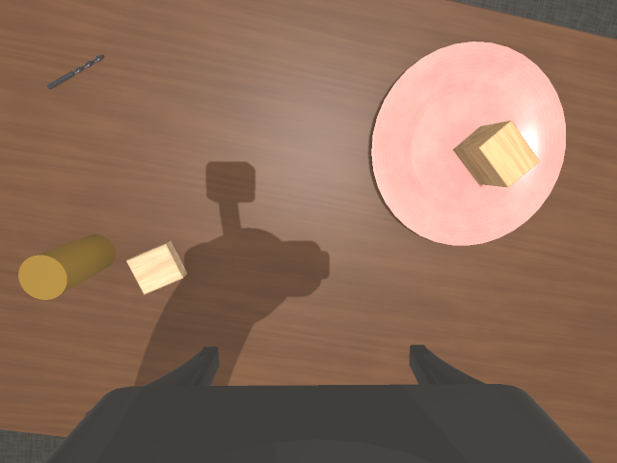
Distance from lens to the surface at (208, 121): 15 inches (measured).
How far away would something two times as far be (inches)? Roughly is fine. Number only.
30
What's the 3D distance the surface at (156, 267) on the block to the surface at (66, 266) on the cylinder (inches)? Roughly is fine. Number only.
3
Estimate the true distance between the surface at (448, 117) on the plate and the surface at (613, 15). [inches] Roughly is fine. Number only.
45
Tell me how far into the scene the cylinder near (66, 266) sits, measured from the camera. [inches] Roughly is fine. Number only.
12
